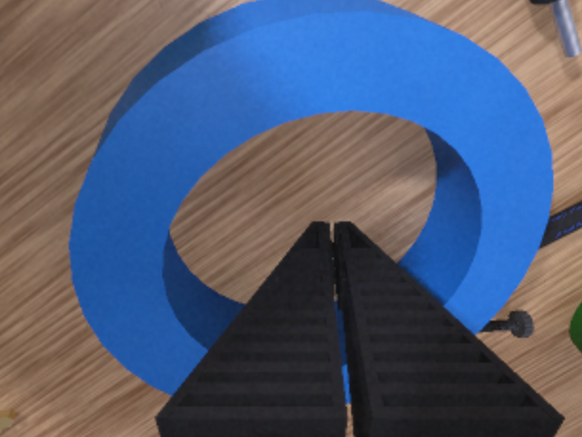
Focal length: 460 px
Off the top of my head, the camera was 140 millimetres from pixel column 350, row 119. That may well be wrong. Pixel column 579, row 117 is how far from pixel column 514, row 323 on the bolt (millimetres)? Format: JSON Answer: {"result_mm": 76}
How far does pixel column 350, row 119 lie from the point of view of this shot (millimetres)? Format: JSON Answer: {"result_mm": 115}
